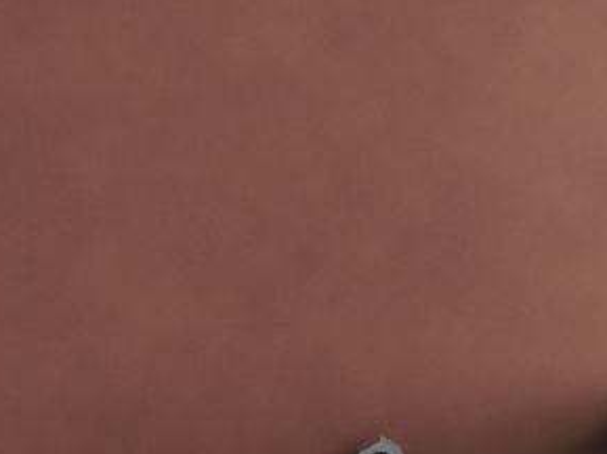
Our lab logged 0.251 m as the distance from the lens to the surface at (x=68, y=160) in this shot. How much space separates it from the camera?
0.251 m

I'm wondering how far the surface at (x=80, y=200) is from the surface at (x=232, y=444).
approximately 0.083 m

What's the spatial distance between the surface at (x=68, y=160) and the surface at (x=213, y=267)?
approximately 0.051 m

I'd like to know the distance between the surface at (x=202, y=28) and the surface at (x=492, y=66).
approximately 0.084 m

